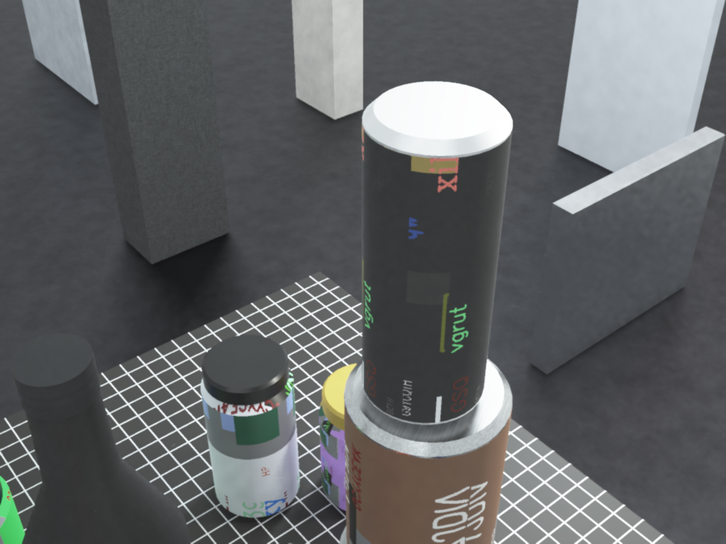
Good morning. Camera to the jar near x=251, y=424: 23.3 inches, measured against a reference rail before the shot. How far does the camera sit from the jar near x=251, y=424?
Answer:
23.3 inches.
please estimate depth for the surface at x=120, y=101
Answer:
Approx. 84.2 inches.
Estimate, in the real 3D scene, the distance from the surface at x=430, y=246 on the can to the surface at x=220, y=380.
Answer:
Approx. 11.7 inches.
